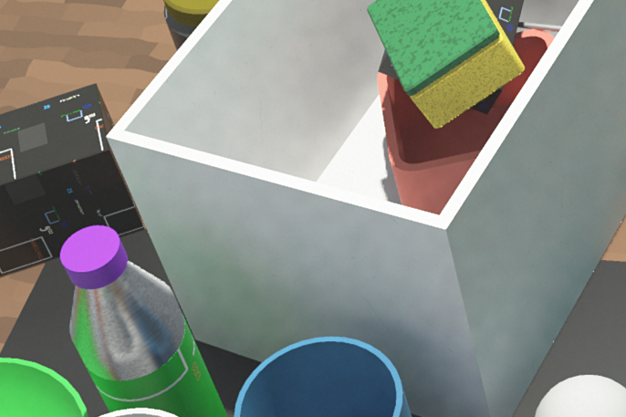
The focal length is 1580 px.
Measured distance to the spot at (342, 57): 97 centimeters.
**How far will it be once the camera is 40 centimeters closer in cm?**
57 centimeters

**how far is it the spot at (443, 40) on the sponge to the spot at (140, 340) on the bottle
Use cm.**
22.1 centimeters

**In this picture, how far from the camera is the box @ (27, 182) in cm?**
94.2 centimeters

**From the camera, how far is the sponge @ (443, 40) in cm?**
81.7 centimeters

